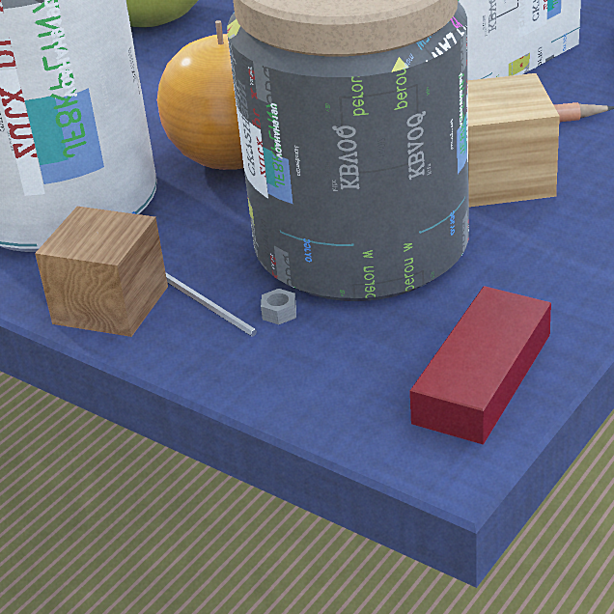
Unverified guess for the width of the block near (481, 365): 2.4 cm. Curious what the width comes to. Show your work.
Distance ≈ 47.6 cm
Opposite edges: (444, 341), (519, 386)
Apparent span = √((519 − 444)² + (386 − 341)²) = 87 px
Focal length ≈ 1330 px
Actual span = distance × apparent span / focal length = 47.6 × 87 / 1330 = 3.1 cm
